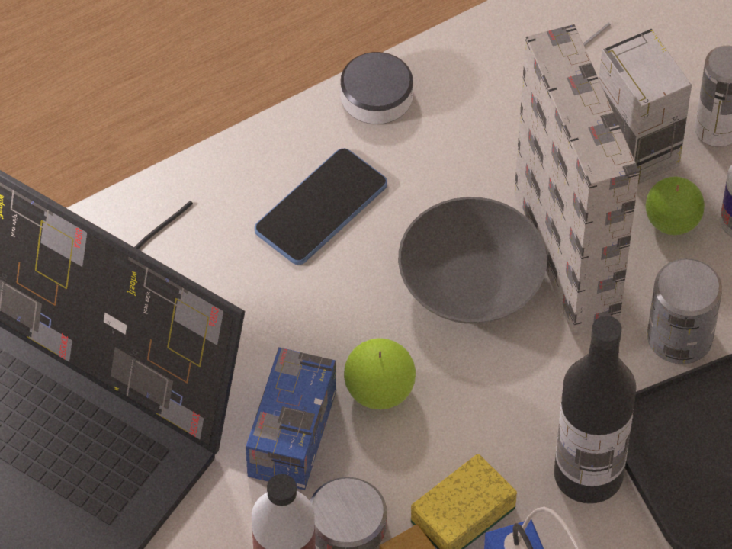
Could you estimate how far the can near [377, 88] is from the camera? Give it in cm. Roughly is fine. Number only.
365

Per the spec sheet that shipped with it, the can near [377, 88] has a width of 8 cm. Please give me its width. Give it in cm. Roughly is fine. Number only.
8

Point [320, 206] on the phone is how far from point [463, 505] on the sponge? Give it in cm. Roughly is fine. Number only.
41

